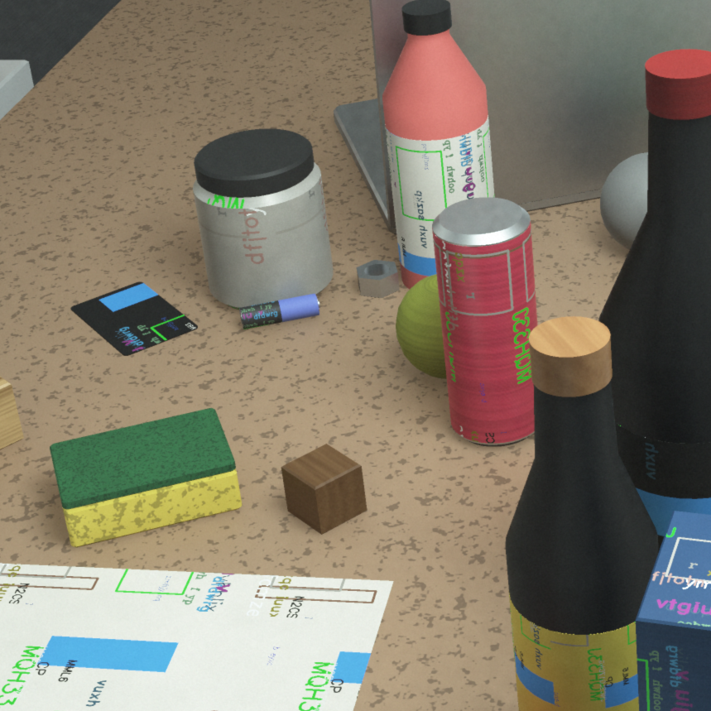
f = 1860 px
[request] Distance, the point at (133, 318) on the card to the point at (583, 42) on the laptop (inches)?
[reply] 13.7 inches
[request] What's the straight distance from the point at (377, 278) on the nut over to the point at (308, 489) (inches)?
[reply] 10.2 inches
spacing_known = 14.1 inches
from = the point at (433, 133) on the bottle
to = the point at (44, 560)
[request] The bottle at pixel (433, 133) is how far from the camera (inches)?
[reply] 45.1 inches
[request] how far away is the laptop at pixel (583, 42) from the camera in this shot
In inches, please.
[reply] 48.2 inches
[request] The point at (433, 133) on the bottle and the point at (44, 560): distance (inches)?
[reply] 14.1 inches
